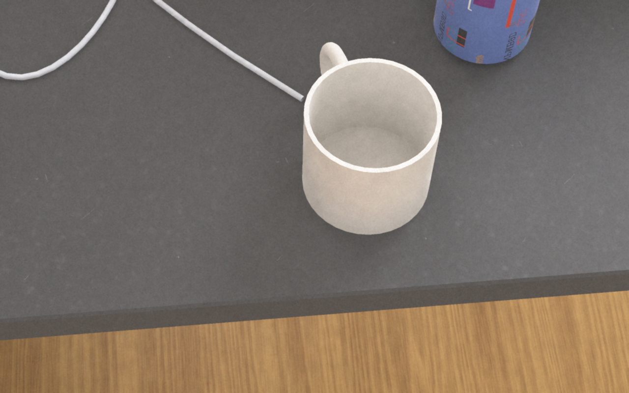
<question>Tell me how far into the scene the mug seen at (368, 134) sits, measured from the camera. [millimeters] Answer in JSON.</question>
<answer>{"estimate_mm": 846}</answer>
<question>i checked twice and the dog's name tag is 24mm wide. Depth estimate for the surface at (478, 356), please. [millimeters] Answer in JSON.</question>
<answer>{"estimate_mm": 1717}</answer>
